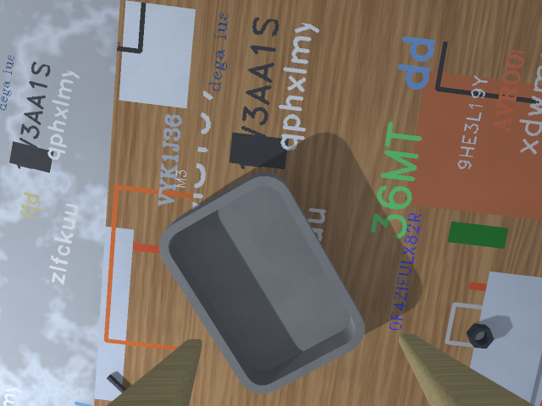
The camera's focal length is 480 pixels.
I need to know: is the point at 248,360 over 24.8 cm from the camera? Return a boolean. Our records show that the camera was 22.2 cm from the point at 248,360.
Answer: False
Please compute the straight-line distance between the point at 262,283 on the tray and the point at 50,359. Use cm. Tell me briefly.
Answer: It comes to 10.7 cm.
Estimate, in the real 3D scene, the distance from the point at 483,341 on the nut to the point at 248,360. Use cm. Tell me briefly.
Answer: Straight line: 10.8 cm.
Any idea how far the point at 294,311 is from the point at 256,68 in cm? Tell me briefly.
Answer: It comes to 10.8 cm.
